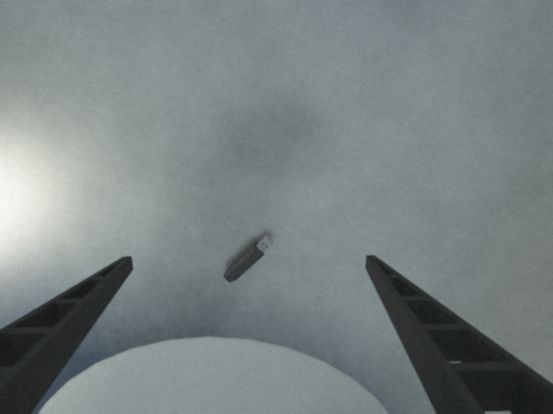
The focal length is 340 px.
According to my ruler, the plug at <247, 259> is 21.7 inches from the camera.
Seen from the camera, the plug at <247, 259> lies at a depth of 21.7 inches.
